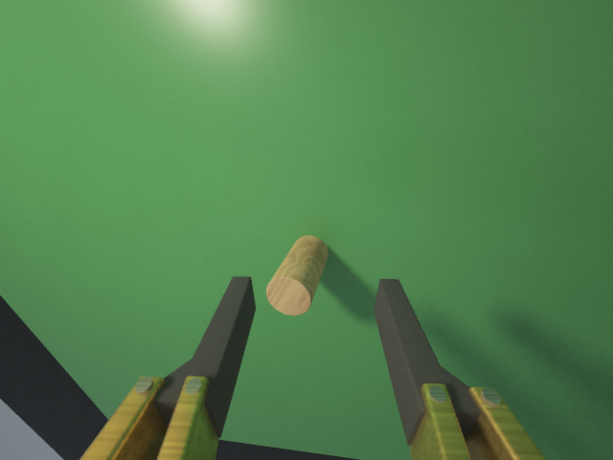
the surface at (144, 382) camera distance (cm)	8
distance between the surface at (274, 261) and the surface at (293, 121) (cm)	14
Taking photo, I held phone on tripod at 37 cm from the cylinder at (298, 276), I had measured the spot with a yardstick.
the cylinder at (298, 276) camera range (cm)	37
